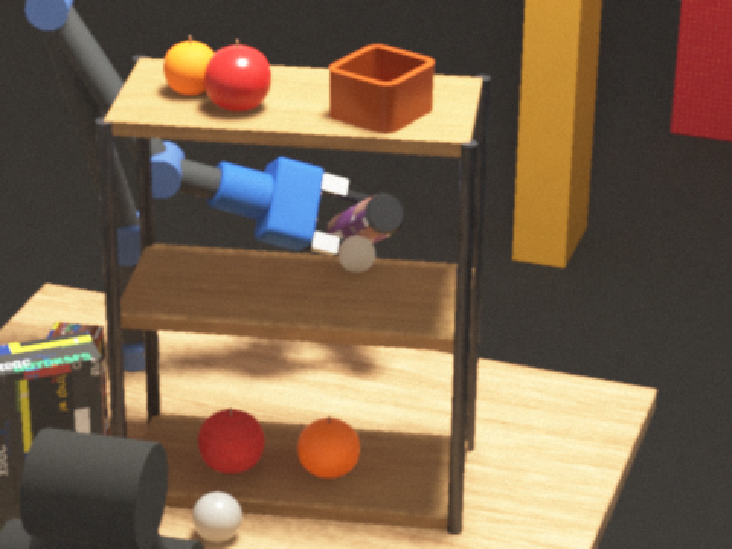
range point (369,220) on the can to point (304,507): 38 centimeters.
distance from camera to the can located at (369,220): 268 centimeters.
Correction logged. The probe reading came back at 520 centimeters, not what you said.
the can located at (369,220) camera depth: 520 centimeters.
